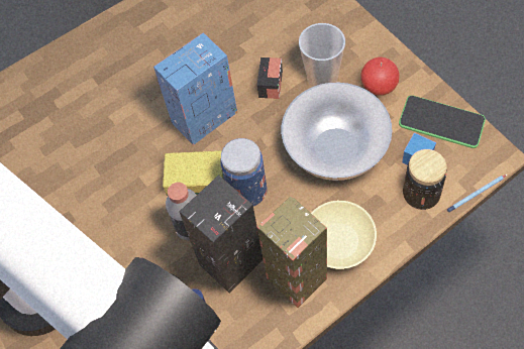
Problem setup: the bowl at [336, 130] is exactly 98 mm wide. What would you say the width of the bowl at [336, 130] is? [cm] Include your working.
Physical span = 9.8 cm (your figure)
So the width is 9.8 cm.
